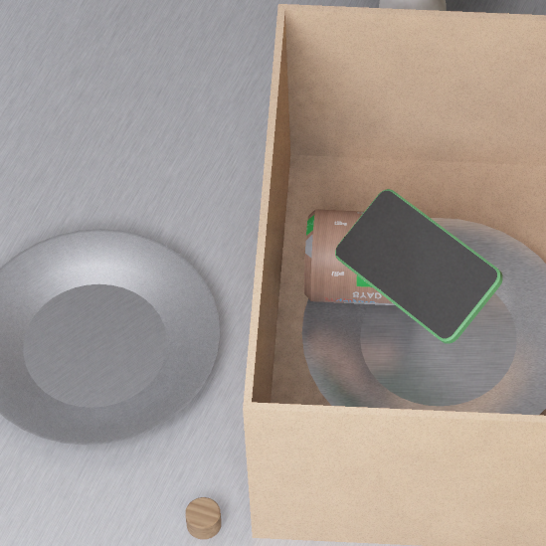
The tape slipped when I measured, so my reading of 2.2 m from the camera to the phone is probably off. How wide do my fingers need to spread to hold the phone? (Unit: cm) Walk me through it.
Distance ≈ 237.5 cm
Edges: (391, 300), (446, 230)
Size in the image = √((446 - 391)² + (300 - 230)²) = 89 px
Focal length ≈ 2820 px
Actual size = distance × size in the image / focal length = 237.5 × 89 / 2820 = 7.5 cm
